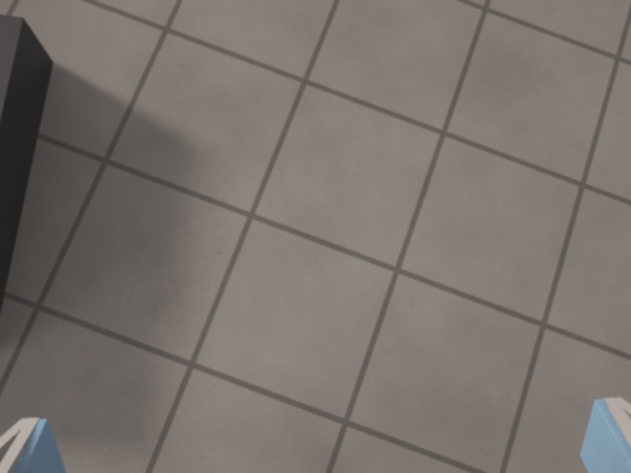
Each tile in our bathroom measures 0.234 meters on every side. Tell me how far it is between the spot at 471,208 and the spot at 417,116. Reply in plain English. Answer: That's roughly 0.042 meters.
